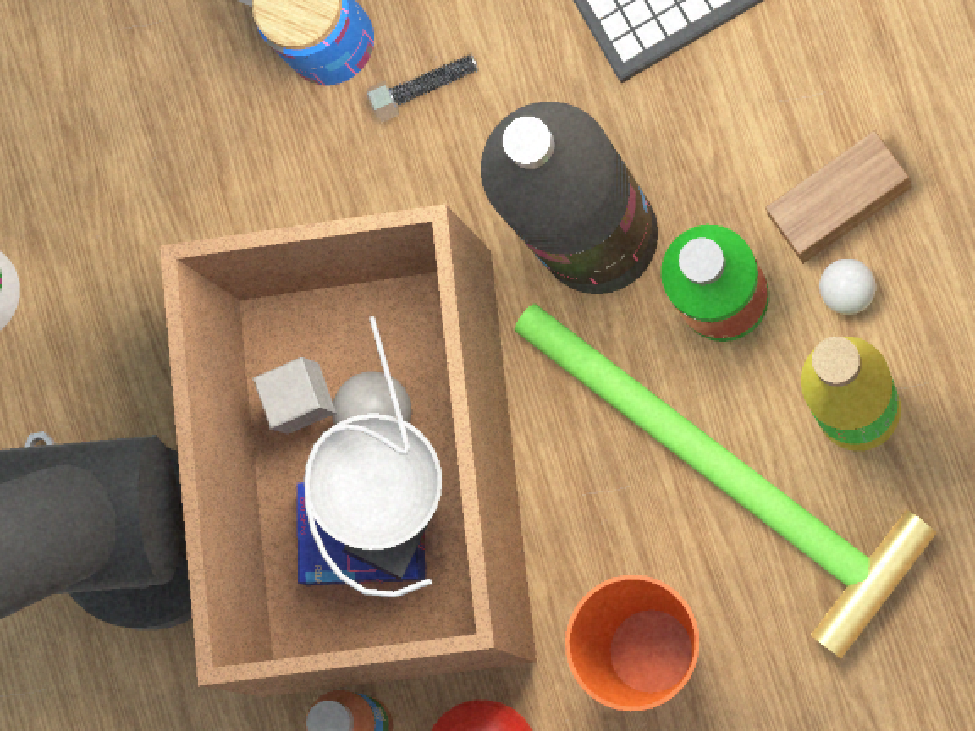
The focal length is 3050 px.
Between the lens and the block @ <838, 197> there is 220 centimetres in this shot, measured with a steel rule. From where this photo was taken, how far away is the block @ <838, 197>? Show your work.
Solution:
Depth = 220.0 cm, as given
No estimate is needed, so the answer is 220.0 cm.
